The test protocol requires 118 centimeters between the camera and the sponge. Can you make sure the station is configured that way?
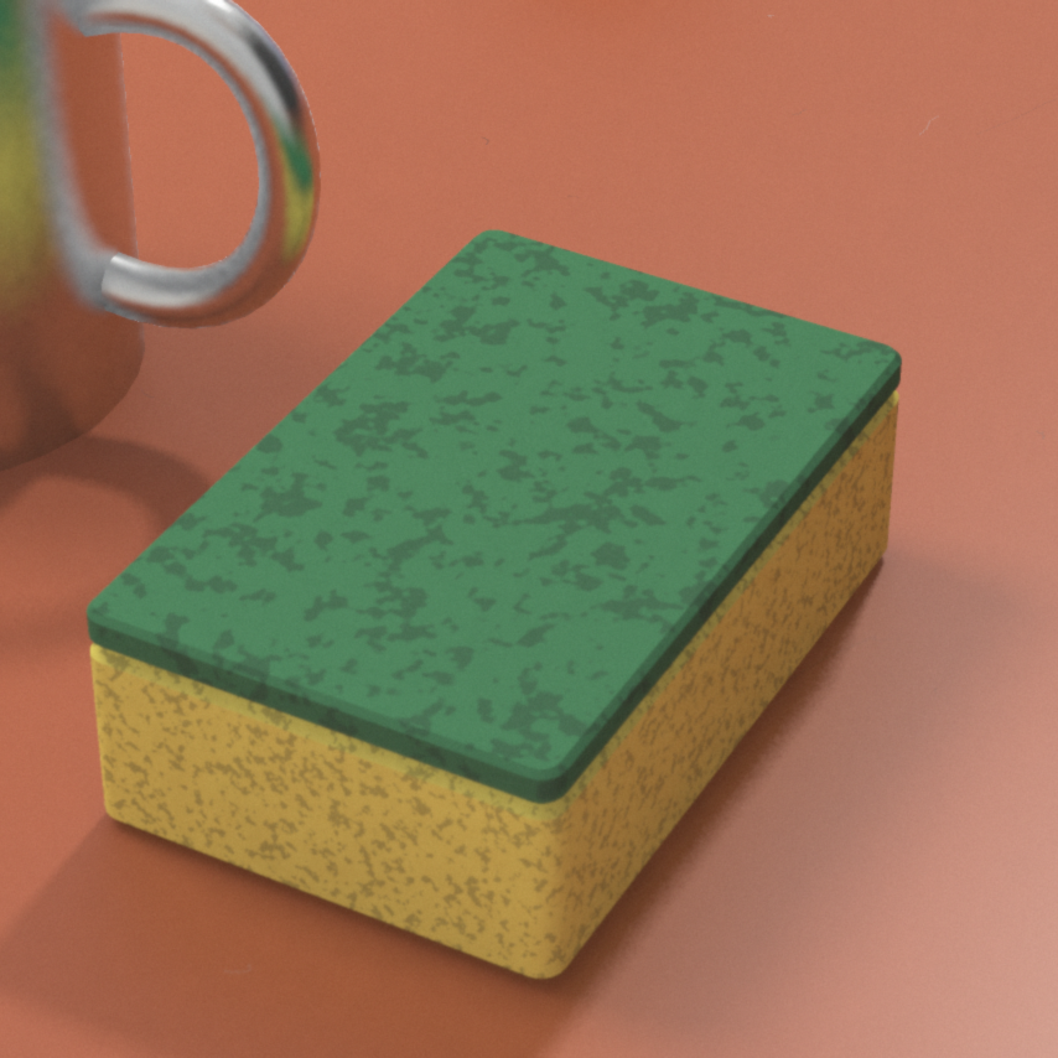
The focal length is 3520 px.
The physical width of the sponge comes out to 8 centimeters.
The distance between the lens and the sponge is 49 centimeters.
